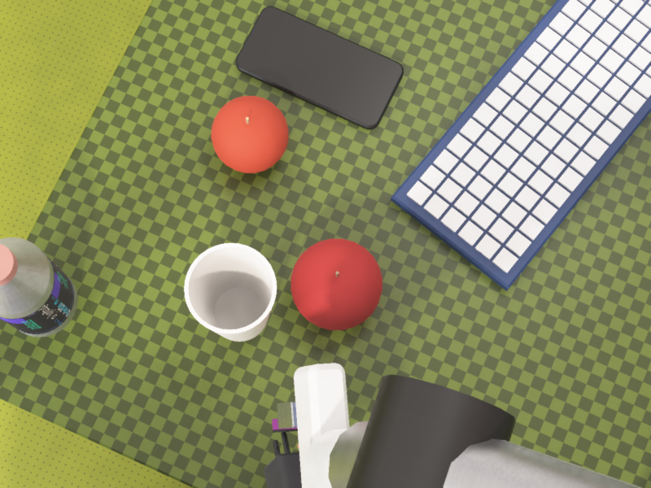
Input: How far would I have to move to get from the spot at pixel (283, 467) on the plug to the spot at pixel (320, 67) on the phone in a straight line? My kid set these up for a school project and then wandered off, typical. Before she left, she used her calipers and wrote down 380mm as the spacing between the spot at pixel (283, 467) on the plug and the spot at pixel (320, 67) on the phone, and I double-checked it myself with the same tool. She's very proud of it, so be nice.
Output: 380mm
